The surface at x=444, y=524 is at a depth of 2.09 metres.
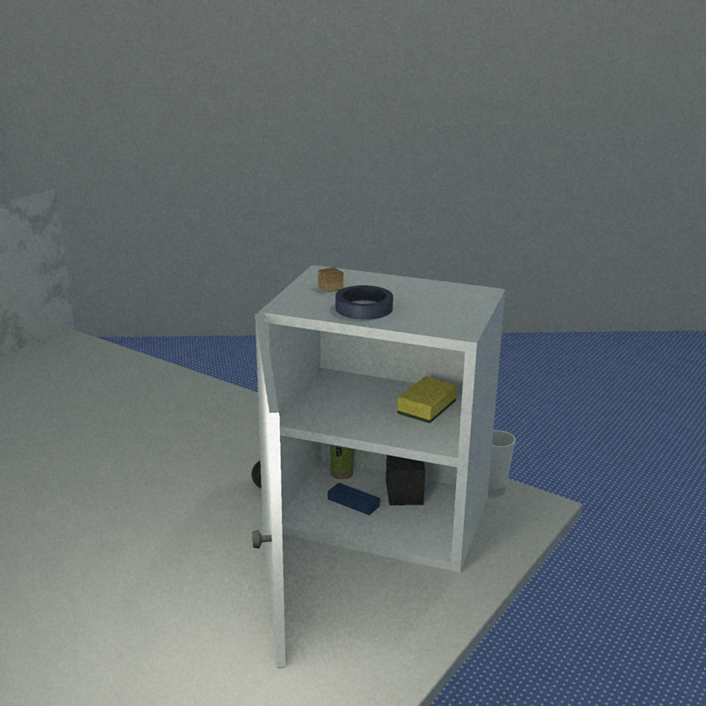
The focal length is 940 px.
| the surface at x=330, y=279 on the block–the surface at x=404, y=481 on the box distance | 0.5 metres |
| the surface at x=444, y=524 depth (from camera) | 2.09 metres |
